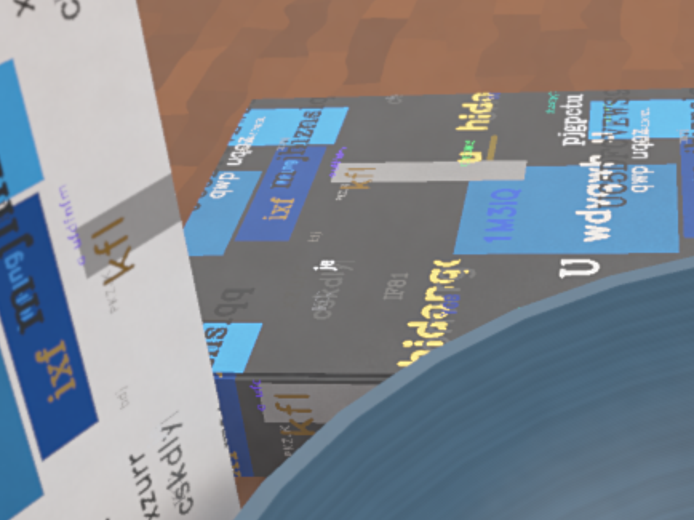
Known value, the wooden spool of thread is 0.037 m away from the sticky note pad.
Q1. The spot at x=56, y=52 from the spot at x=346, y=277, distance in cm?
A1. ~15.4cm.

